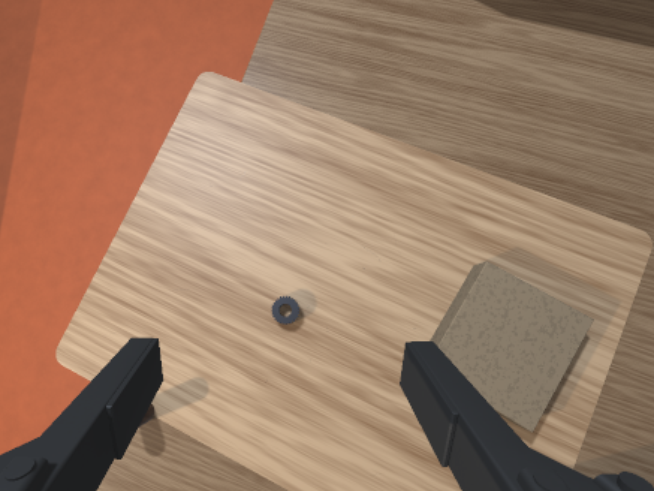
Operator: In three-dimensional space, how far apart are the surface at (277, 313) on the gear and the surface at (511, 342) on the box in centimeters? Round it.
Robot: Roughly 23 centimeters.
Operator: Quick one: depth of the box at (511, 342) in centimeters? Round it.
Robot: The camera is 36 centimeters from the box at (511, 342).
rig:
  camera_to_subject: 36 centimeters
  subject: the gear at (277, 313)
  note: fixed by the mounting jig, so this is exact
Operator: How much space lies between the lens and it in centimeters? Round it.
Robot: Depth: 36 centimeters.
